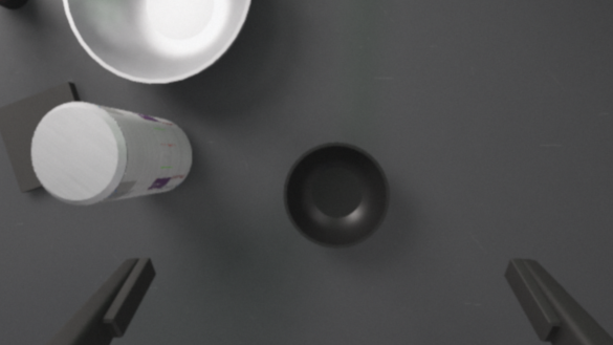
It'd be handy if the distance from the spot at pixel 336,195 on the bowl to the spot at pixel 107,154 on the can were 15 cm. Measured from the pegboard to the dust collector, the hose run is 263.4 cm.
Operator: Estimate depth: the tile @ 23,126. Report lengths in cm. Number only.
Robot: 37.2
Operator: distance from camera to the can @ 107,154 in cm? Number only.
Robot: 25.1
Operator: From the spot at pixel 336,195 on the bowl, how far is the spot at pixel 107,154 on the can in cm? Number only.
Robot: 19.2
